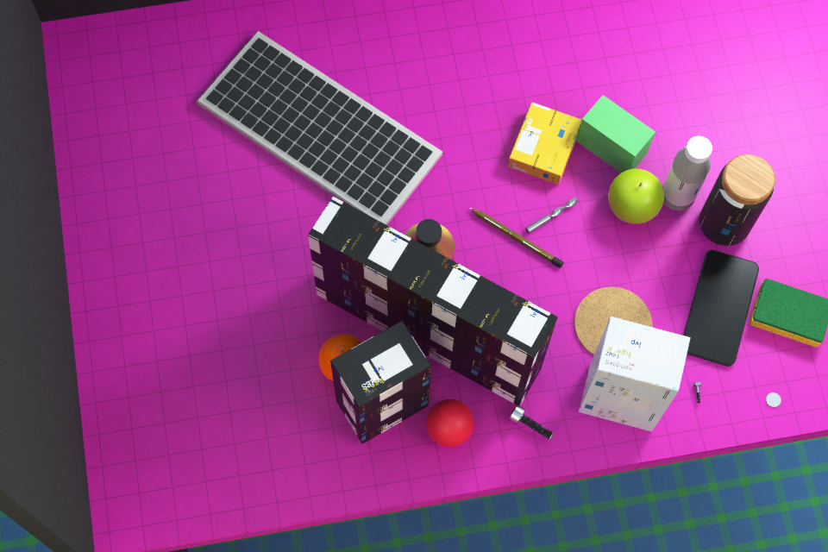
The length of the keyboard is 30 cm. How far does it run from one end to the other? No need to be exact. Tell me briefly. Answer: 30 cm.
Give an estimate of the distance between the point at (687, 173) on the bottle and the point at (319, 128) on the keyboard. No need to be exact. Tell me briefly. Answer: Straight line: 47 cm.
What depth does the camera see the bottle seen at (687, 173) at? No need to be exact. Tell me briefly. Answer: It's 173 cm away.
